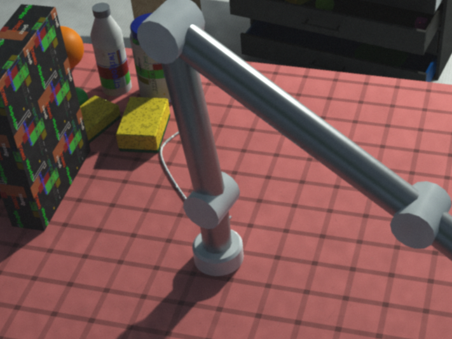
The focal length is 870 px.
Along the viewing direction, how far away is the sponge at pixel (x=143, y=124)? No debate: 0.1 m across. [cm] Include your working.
True span ≈ 10.0 cm (from the question)
Endpoints: (119, 123), (166, 126)
Apparent span = sqrt((166 - 119)^2 + (126 - 123)^2) = 47 px
Distance = focal length * true span / apparent span = 870 * 10.0 / 47 = 185.1 cm
